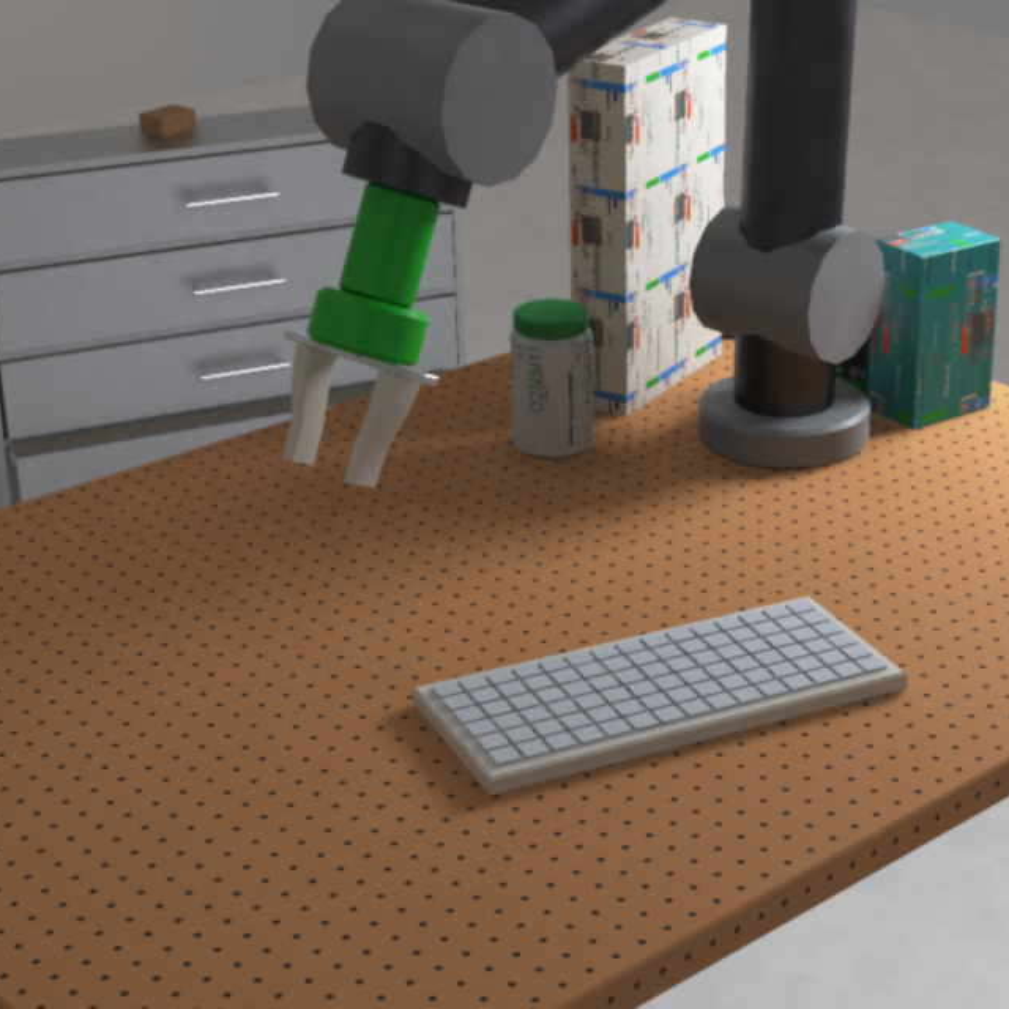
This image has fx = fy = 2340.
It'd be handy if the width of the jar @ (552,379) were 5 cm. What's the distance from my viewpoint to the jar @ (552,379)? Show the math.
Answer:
True size ≈ 6.5 cm
Edge pixels: (511, 379), (591, 379)
Apparent size = 591 - 511 = 80 px
Distance = focal length * true size / apparent size = 2340 * 6.5 / 80 = 190.1 cm
